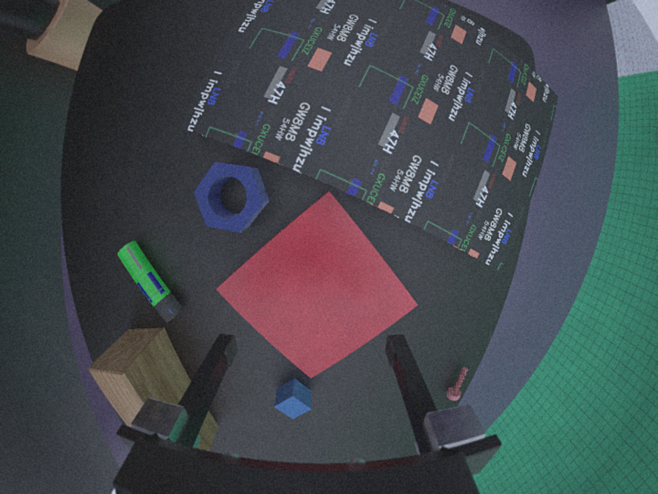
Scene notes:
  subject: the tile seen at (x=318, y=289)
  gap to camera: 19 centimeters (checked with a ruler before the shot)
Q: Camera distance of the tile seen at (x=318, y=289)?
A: 19 centimeters
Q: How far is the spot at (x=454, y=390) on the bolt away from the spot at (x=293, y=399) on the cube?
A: about 17 centimeters
